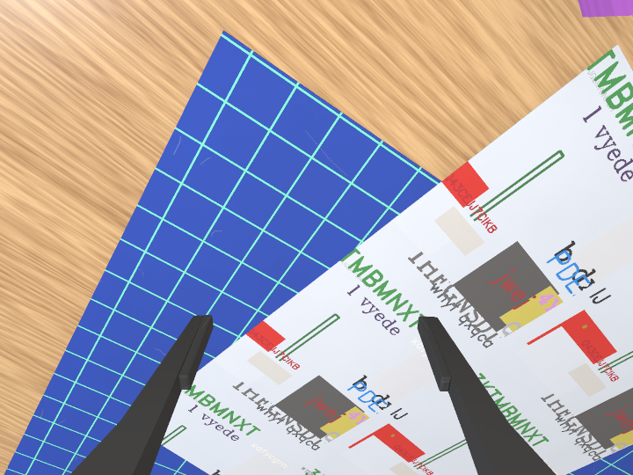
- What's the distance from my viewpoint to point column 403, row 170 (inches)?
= 6.7
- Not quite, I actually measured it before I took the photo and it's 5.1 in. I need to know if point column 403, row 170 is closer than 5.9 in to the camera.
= Yes
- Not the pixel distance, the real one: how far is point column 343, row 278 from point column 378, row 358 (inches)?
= 1.6
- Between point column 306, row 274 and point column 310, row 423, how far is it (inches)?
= 3
